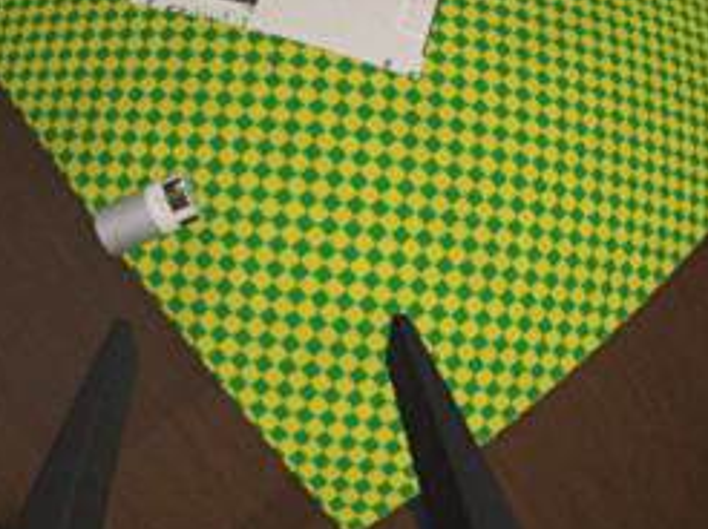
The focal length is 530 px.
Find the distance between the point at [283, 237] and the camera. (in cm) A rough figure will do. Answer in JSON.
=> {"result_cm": 33}
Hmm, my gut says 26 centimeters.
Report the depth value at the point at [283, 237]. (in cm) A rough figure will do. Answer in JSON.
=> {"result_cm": 33}
